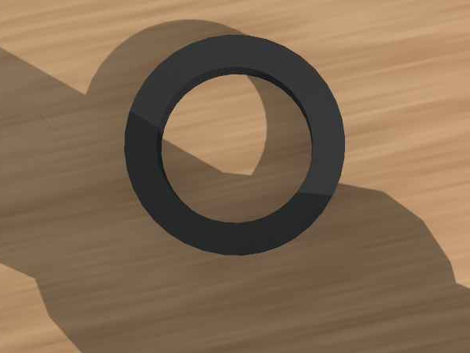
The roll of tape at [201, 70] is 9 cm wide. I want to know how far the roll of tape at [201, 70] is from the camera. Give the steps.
Real span ~ 9.0 cm (from the question)
Opposite edges: (124, 145), (344, 145)
Span in pixels = 344 - 124 = 220 px
Focal length ~ 1240 px
Distance from the camera = focal length * real span / span in pixels = 1240 * 9.0 / 220 = 50.7 cm
